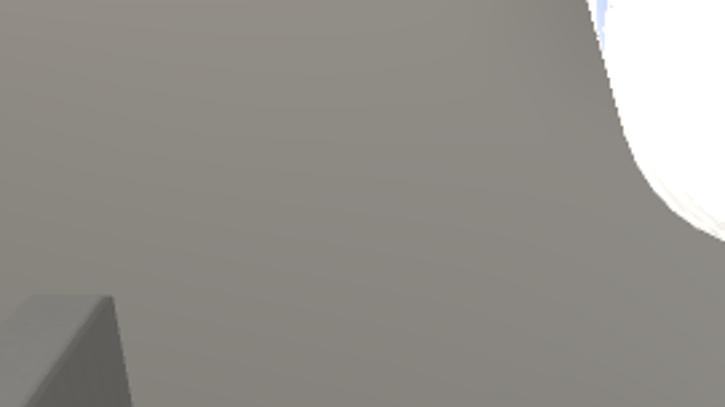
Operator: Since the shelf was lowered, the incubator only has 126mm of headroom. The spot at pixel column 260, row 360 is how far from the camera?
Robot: It's about 316mm away.
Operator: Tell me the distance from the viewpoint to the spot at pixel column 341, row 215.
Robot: The depth is 287mm.
